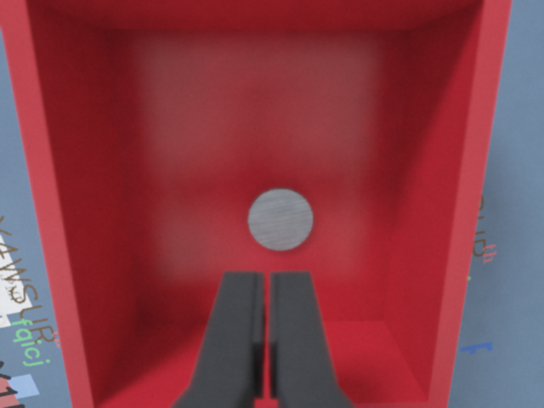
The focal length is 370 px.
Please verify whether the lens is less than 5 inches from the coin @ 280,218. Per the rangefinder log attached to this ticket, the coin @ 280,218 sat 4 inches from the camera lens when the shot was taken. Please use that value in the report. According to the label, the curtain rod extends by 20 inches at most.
yes
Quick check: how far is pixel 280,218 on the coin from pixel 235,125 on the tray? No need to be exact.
1 inch
